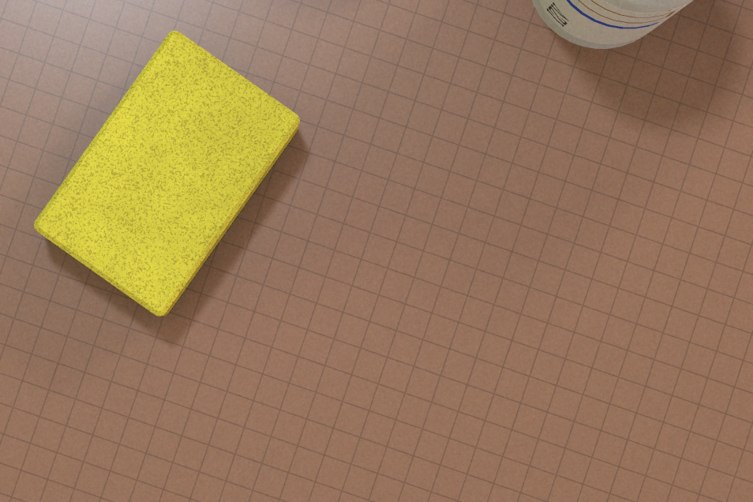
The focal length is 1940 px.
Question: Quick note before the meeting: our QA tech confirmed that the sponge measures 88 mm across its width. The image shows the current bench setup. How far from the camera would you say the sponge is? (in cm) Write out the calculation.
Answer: Actual size = 8.8 cm (your figure)
Edges: (102, 127), (233, 220)
Apparent size = √((233 - 102)² + (220 - 127)²) = 161 px
Distance from the camera = focal length × actual size / apparent size = 1940 × 8.8 / 161 = 106.0 cm
